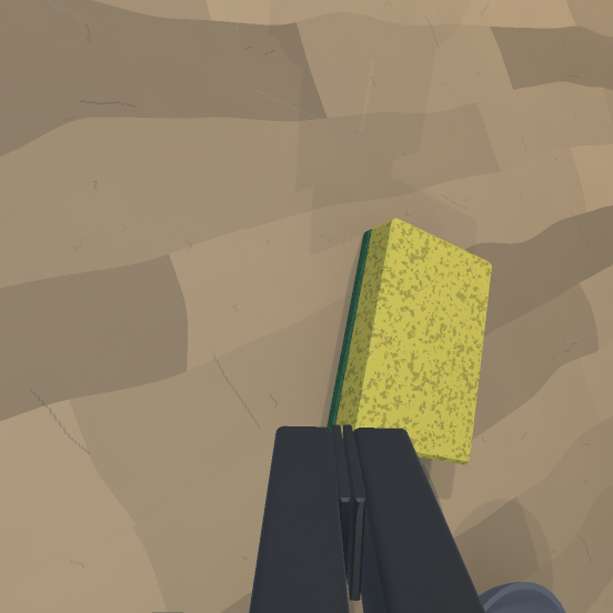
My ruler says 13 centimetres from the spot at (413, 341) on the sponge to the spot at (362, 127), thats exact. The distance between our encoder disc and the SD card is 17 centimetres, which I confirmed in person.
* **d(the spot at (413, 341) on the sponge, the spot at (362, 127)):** 13 centimetres
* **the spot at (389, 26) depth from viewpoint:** 27 centimetres
